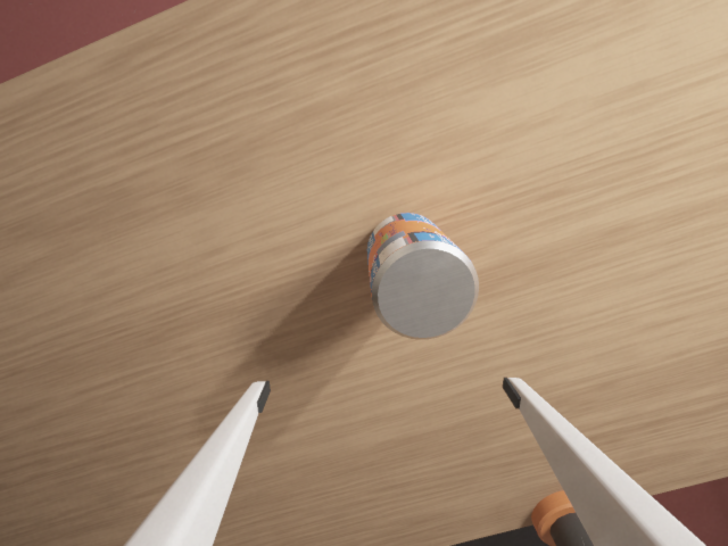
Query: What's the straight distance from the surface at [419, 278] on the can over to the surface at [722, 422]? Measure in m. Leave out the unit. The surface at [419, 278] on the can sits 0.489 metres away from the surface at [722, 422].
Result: 0.489
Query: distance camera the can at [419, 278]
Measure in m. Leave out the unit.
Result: 0.222
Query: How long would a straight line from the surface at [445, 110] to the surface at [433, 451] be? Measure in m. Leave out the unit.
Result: 0.389
